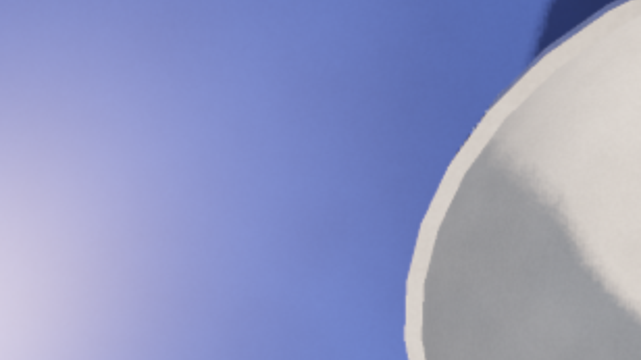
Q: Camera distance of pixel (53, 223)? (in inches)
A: about 8.8 in
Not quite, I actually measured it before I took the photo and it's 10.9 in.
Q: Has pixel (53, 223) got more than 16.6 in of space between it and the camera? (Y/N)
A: N
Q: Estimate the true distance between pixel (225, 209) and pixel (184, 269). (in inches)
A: about 0.9 in
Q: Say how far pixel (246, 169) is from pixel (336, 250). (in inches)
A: about 1.3 in
